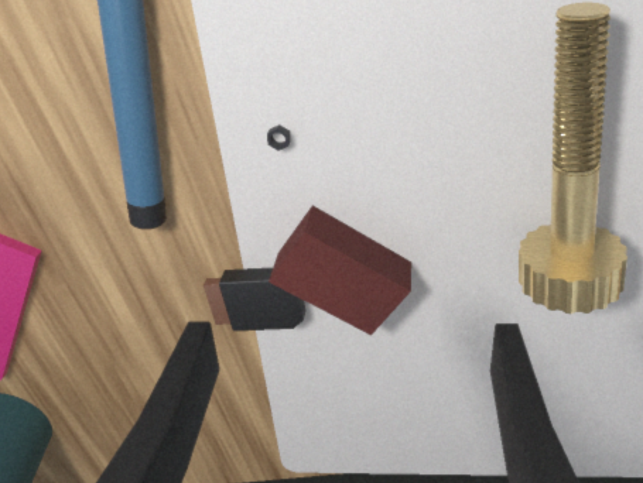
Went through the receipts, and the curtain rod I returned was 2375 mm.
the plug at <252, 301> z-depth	343 mm
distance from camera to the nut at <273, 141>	299 mm
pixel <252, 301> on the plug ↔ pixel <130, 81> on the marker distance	125 mm
